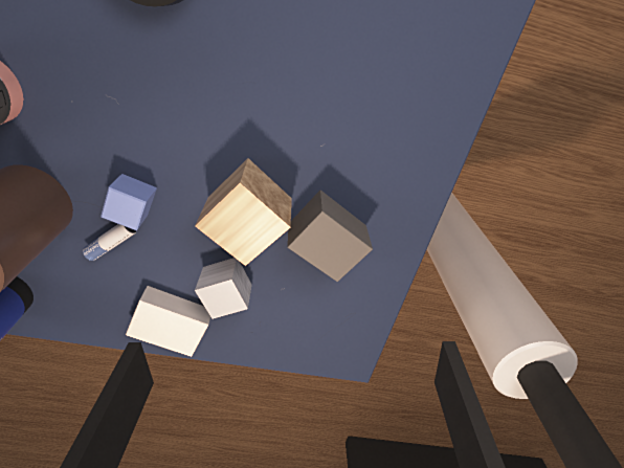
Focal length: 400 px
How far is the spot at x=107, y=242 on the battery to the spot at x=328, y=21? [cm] 25
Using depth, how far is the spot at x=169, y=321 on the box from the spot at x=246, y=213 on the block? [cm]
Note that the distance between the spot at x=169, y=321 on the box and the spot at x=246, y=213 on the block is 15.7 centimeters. 15.7
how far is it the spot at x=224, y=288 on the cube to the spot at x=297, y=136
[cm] 14.2
